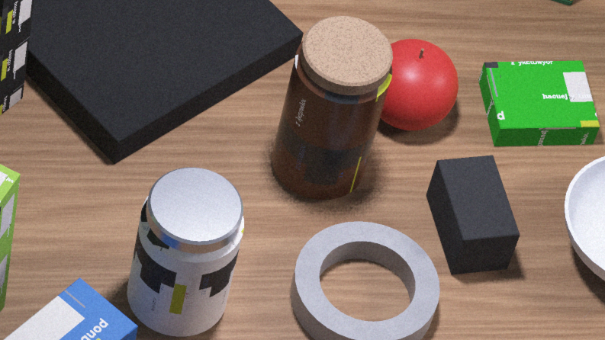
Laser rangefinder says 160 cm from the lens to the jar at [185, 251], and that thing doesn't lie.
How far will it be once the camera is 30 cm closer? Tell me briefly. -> That comes to 130 cm.
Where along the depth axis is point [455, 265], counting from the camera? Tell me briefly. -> The camera is 173 cm from point [455, 265].
